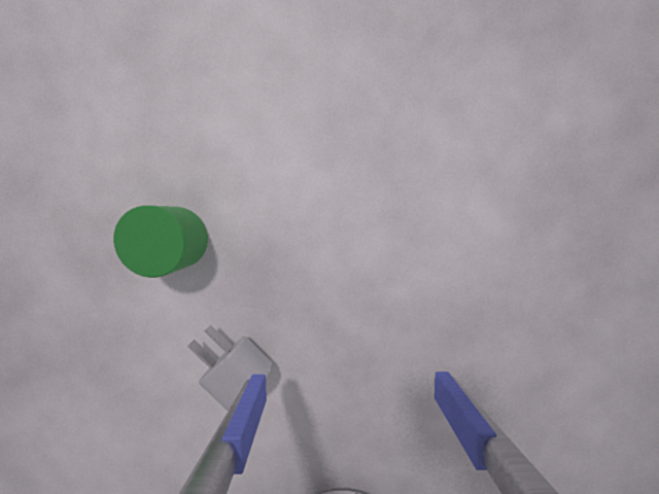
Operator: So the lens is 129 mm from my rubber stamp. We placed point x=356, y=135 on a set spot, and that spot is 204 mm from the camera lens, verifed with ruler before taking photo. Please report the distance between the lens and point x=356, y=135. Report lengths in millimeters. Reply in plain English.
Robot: In camera coordinates, point x=356, y=135 has a depth of 204 mm.
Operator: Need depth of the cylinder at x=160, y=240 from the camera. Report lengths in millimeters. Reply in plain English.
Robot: Seen from the camera, the cylinder at x=160, y=240 lies at a depth of 179 mm.
